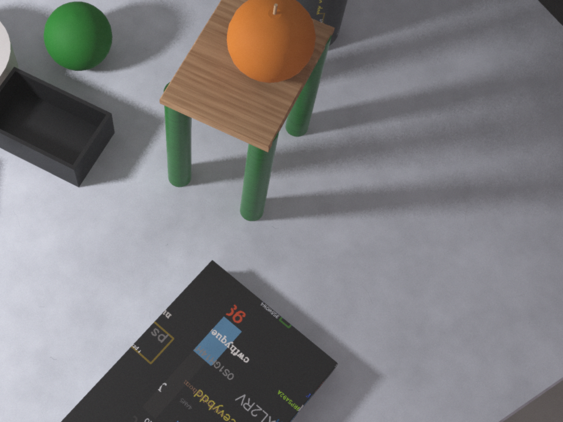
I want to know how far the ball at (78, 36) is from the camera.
0.812 meters.
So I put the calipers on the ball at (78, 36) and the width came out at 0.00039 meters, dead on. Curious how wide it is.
I think there's been a mix-up: it looks like 0.065 meters, not 0.00039 meters.
